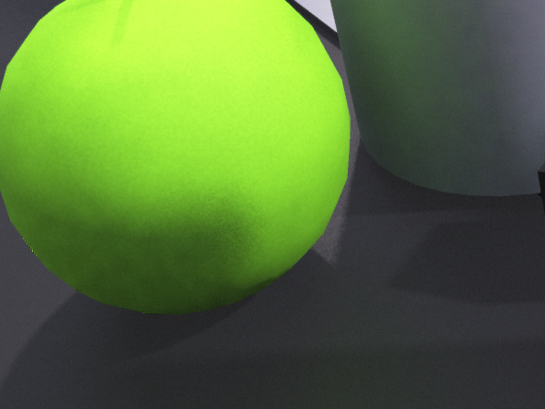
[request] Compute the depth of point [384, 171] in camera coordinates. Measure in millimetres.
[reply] 482
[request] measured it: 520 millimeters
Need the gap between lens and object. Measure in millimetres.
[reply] 520
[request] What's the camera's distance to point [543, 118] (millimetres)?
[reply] 481
